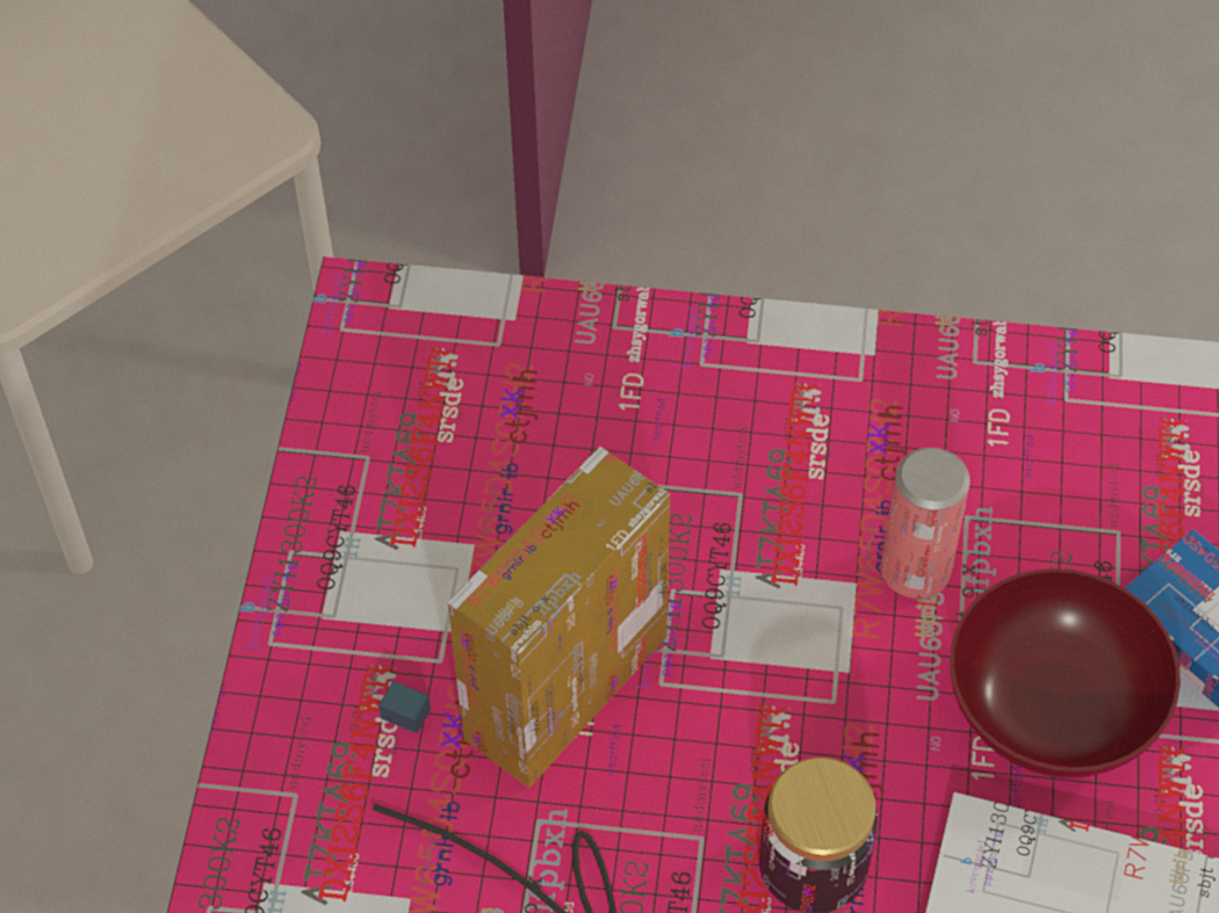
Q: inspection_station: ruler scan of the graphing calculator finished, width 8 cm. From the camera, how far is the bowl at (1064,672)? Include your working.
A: Physical size ≈ 16.4 cm
Endpoints: (951, 673), (1180, 673)
Size in the image = 1180 - 951 = 229 px
Focal length ≈ 2490 px
Distance from the camera = focal length · physical size / size in the image = 2490 · 16.4 / 229 = 178.3 cm
